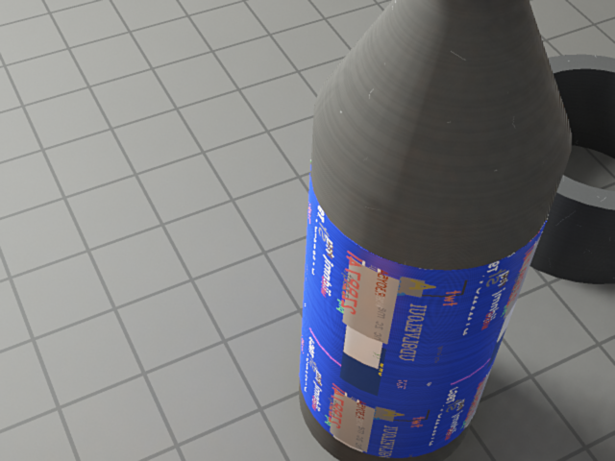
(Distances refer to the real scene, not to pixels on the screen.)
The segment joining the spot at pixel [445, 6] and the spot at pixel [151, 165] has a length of 250 millimeters.
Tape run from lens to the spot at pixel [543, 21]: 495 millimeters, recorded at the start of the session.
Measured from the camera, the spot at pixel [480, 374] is 281 millimeters away.
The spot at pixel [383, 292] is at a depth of 236 millimeters.
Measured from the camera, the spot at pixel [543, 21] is 495 millimeters away.
